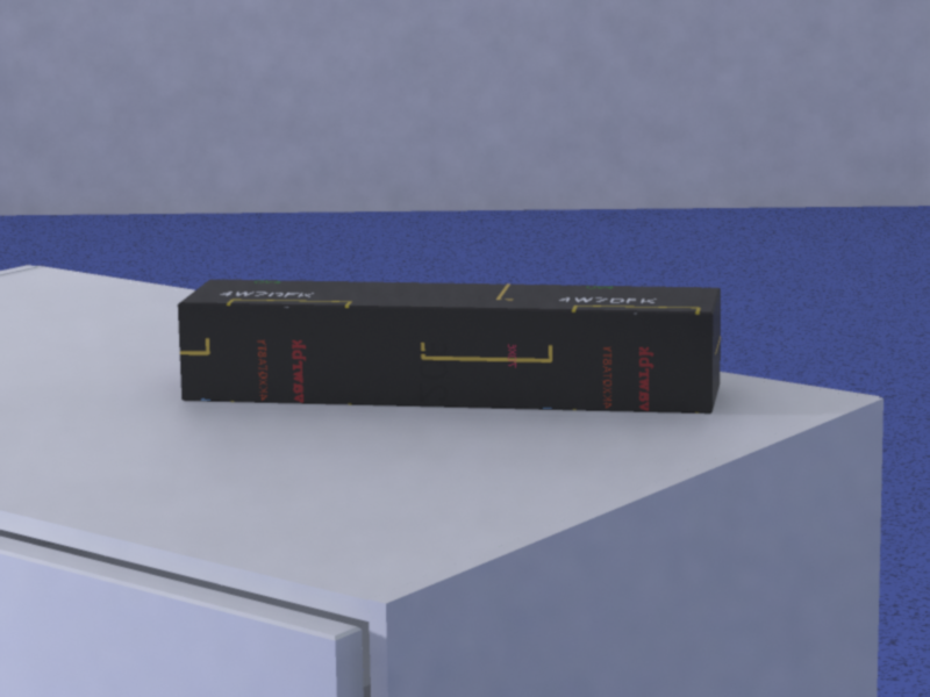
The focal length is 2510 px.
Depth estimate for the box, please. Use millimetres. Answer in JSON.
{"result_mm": 951}
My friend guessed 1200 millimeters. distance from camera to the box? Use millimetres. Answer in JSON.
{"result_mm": 951}
